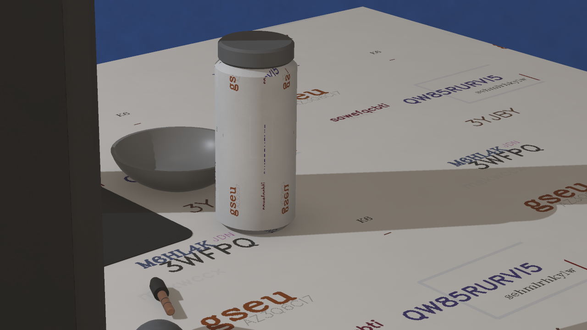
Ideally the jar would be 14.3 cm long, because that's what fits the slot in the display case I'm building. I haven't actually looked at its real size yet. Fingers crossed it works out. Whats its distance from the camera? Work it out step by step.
True size ≈ 16.0 cm
Endpoints: (255, 30), (255, 234)
Apparent size = 234 - 30 = 204 px
Focal length ≈ 1490 px
Distance from the camera = focal length × true size / apparent size = 1490 × 16.0 / 204 = 116.9 cm
